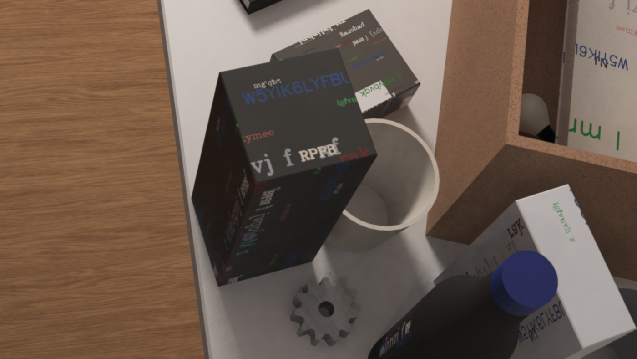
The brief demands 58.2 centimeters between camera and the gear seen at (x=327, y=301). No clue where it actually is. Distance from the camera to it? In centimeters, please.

72.4

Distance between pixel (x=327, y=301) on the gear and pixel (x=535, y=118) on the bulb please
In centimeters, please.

22.1

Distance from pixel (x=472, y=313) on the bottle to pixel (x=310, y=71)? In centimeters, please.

16.1

